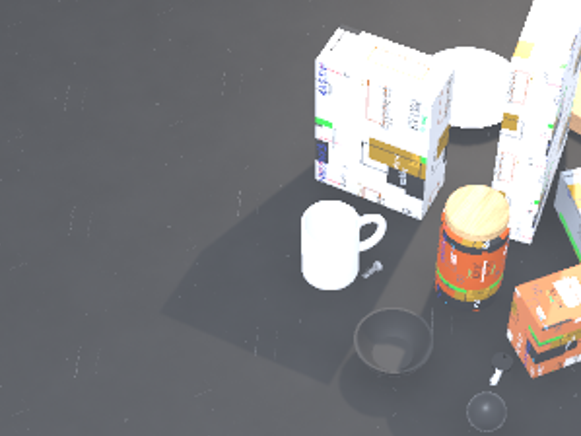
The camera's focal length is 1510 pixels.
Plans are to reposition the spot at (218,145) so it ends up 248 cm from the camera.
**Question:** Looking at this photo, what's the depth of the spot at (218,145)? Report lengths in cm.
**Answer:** In camera coordinates, the spot at (218,145) has a depth of 190 cm.

